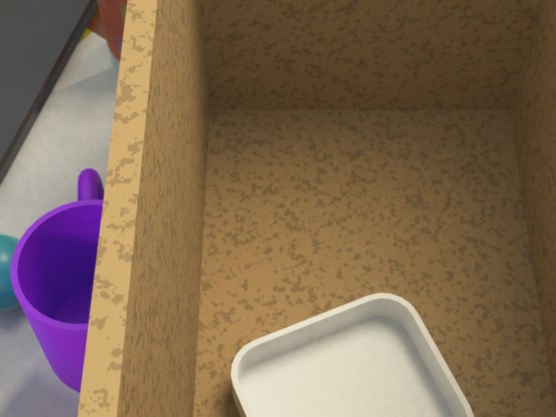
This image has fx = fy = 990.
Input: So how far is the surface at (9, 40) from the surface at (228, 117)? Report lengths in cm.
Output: 14.7 cm
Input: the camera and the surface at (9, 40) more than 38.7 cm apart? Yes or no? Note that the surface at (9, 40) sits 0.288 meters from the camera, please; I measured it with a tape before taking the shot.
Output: no
